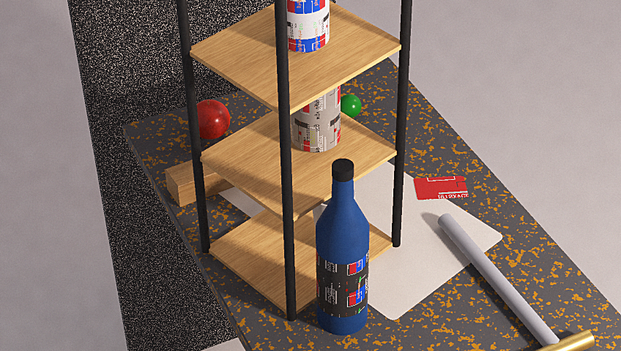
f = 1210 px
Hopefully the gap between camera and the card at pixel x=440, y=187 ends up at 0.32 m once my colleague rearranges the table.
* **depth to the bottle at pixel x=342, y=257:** 1.69 m
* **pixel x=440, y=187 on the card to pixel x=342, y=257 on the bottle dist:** 0.4 m
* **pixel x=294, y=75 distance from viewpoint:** 1.63 m
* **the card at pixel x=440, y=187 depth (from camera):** 2.04 m
